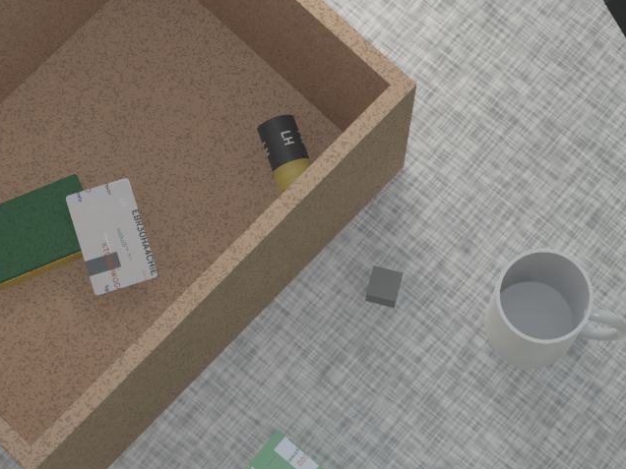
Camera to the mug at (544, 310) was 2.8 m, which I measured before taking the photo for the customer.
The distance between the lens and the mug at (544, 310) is 2.8 m.
